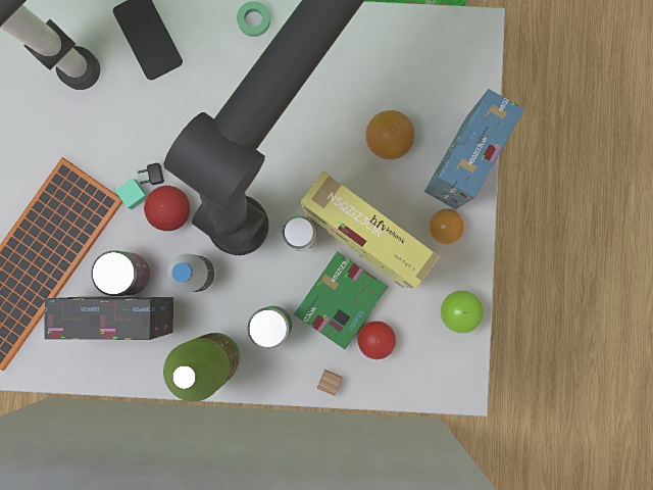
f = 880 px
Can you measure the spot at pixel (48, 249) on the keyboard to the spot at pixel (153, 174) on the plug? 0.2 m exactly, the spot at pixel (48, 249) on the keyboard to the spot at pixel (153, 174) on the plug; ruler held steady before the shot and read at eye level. 0.2 m
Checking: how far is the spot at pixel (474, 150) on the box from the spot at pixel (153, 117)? about 0.5 m
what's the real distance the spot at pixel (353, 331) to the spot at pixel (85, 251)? about 0.4 m
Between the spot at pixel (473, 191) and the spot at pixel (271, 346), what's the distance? about 0.4 m
